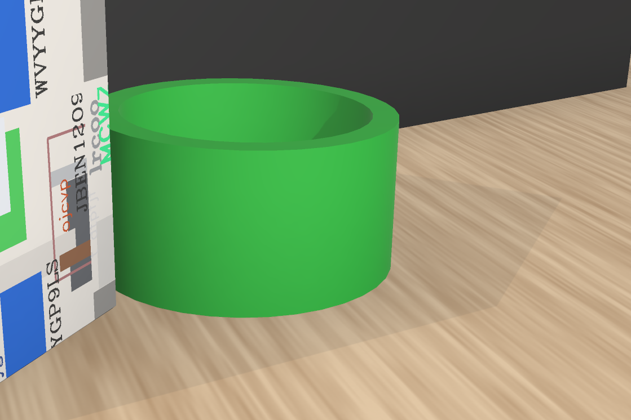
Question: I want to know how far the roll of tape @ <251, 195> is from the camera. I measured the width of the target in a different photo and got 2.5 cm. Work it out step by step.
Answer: Real size: about 8.1 cm
Endpoints: (112, 198), (394, 198)
Size in the image = 394 - 112 = 282 px
Focal length: about 1020 px
Depth = focal length * real size / size in the image = 1020 * 8.1 / 282 = 29.3 cm
